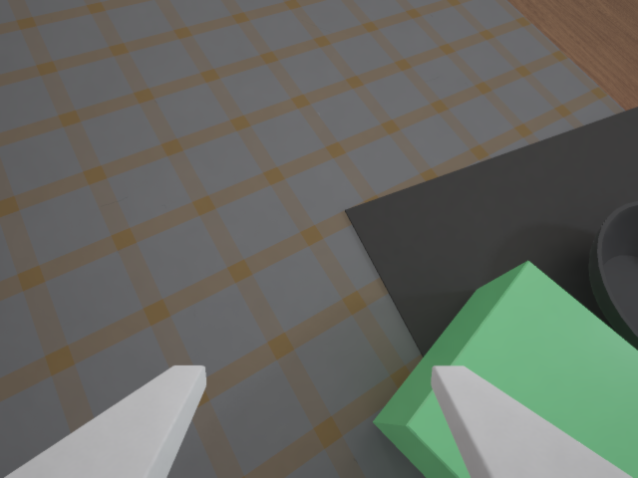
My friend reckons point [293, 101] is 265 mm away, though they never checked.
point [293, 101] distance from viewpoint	317 mm
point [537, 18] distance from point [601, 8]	341 mm
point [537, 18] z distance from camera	1455 mm
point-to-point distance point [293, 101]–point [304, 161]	62 mm
